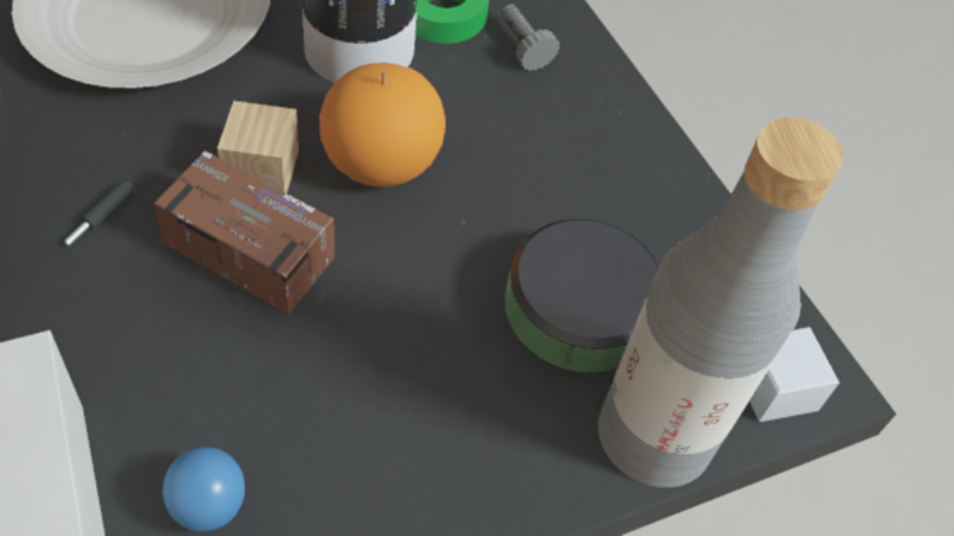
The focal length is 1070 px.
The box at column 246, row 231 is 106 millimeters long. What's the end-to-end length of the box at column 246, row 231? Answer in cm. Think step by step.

Physical size ≈ 10.6 cm (as stated)
There's nothing to calculate: the length is 10.6 cm.
